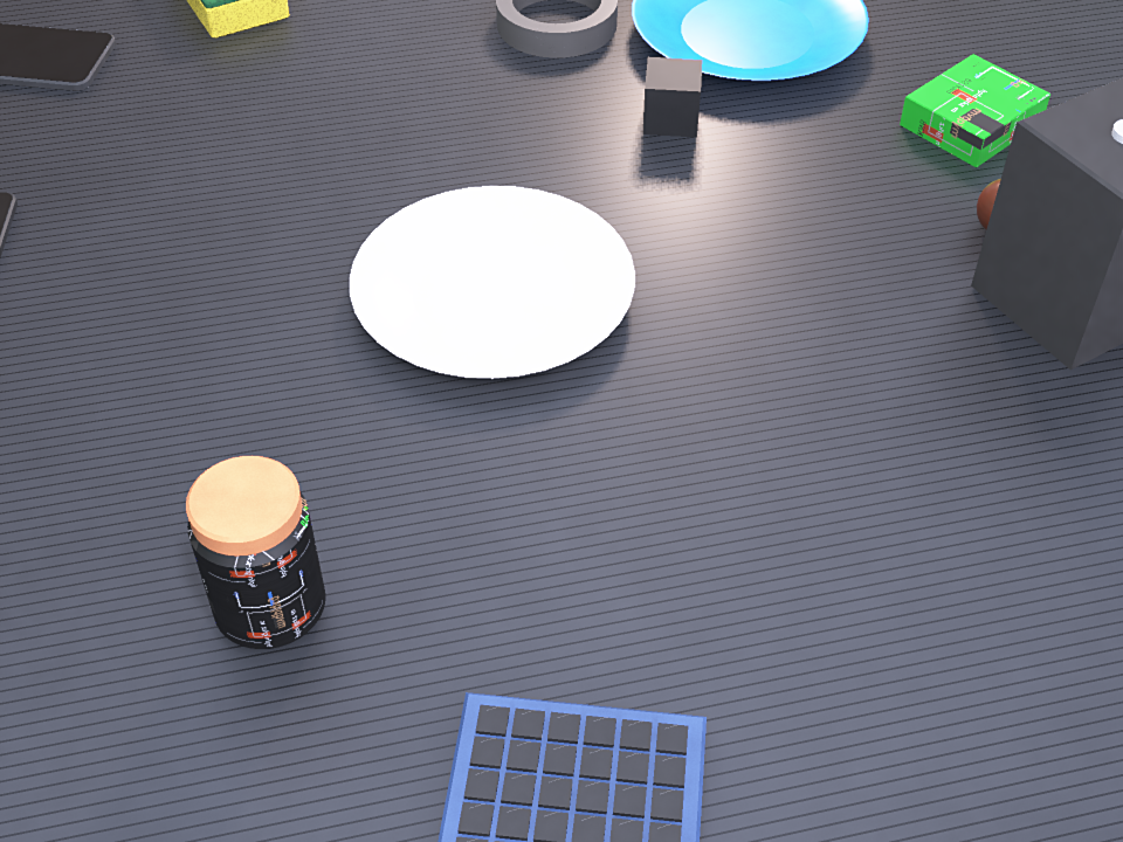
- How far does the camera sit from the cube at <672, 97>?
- 111.2 cm
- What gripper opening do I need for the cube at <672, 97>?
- 4.3 cm
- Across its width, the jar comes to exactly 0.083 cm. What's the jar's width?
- Roughly 6.2 cm. The 0.083 cm figure must have the wrong number or unit.
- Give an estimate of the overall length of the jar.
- 11 cm
